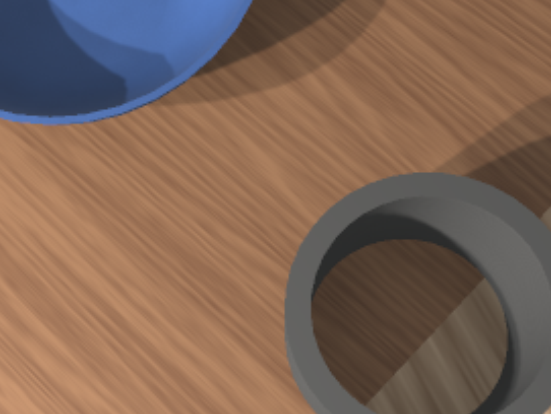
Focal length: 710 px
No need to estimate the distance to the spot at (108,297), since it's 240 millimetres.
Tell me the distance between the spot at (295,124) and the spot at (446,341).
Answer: 92 millimetres.
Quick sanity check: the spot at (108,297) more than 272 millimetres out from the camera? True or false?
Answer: False.
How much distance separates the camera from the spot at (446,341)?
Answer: 234 millimetres.
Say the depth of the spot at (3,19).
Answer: 273 millimetres.
